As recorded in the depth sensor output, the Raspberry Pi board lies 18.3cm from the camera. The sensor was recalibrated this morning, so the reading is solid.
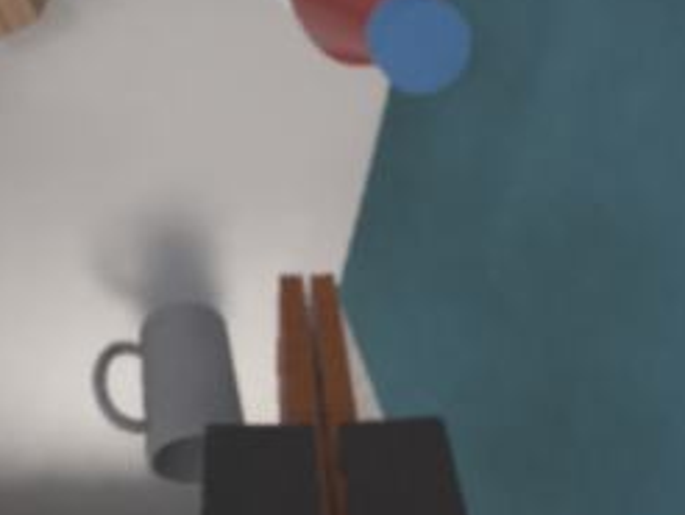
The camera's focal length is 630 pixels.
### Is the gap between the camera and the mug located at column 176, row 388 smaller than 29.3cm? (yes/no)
no

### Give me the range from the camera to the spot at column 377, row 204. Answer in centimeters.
102.5

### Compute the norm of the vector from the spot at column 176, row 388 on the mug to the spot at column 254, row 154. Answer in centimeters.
15.5

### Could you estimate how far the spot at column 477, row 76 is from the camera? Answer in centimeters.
71.8

